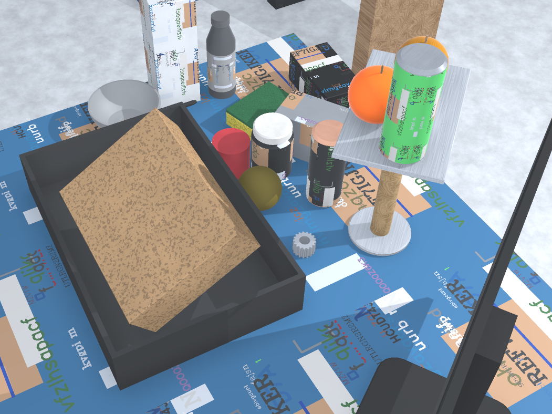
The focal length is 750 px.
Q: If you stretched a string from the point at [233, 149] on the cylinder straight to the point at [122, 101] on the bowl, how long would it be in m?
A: 0.251
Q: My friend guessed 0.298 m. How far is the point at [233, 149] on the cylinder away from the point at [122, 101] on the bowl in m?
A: 0.251
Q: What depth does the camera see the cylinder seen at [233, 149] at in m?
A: 1.13
